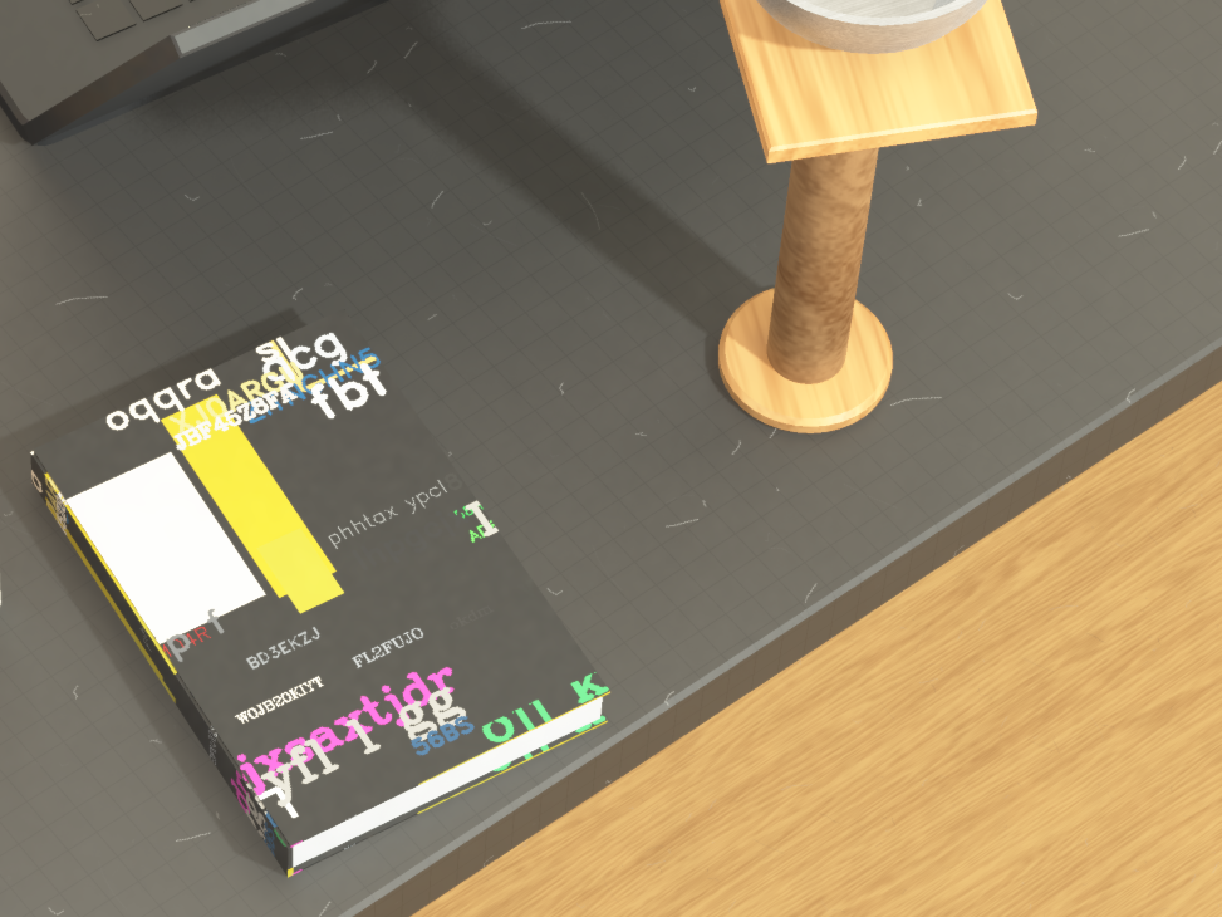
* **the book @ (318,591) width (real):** 0.4 ft.
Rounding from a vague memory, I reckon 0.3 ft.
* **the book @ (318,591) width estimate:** 0.4 ft.
